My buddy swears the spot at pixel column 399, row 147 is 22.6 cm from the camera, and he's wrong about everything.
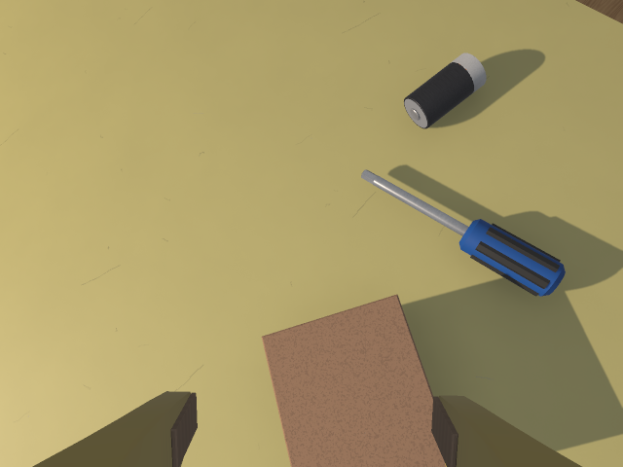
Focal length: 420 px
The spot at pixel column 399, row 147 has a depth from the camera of 29.6 cm.
